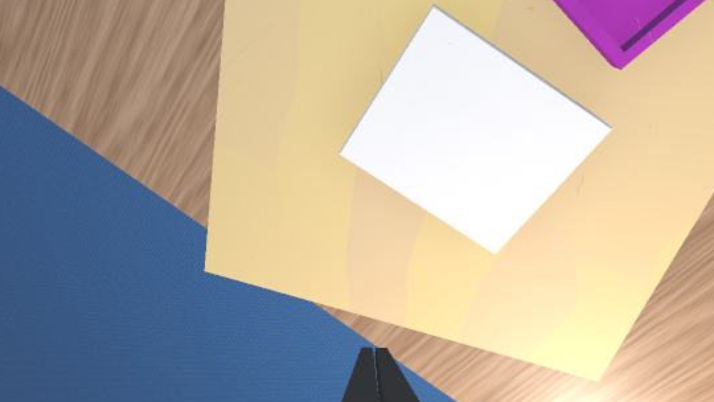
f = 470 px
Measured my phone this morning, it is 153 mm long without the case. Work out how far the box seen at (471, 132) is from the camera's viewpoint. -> I'd estimate 260 mm.
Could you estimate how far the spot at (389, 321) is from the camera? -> About 360 mm.
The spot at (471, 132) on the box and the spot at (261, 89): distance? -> About 137 mm apart.
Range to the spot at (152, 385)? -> Roughly 1403 mm from the viewpoint.
